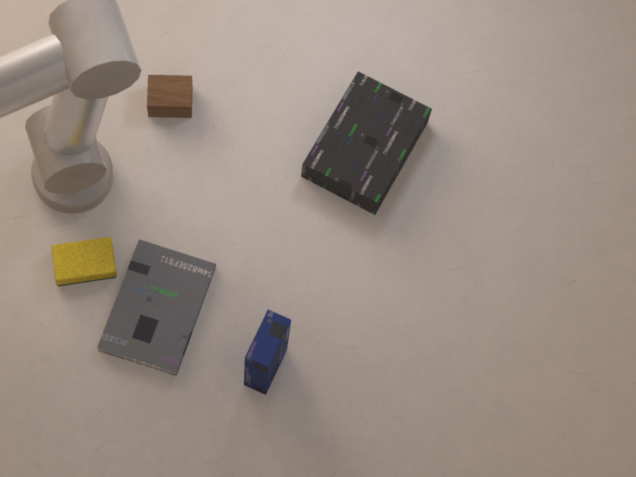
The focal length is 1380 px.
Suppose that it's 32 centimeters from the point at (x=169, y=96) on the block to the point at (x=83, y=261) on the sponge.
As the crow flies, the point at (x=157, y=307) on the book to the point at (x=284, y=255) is 23 centimeters.
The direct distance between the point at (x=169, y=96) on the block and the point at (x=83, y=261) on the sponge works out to 32 centimeters.
